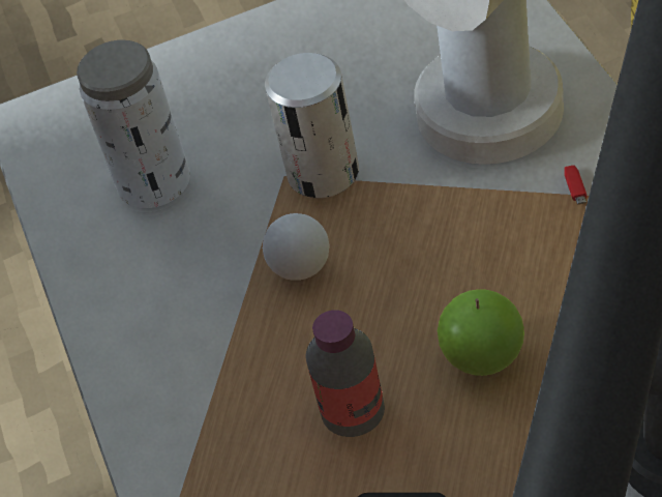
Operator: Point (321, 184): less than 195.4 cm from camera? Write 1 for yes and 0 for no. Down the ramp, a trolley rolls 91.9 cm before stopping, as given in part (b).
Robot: 1
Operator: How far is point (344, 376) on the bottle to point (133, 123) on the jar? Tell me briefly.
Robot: The distance from point (344, 376) on the bottle to point (133, 123) on the jar is 31.6 cm.
